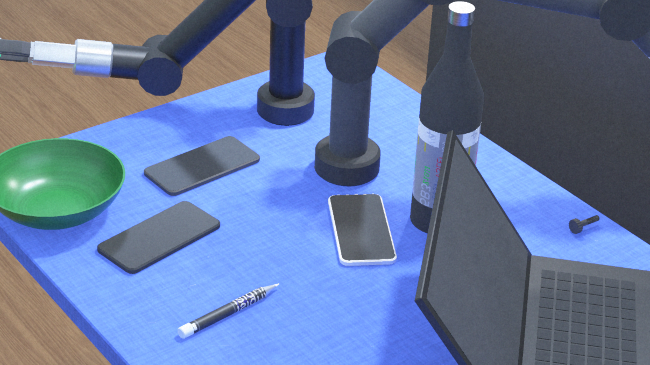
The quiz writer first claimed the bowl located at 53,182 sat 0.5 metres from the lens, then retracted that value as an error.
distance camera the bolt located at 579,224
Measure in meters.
about 1.73 metres

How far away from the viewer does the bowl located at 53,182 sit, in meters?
about 1.78 metres

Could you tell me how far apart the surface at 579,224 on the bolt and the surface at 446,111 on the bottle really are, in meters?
about 0.25 metres

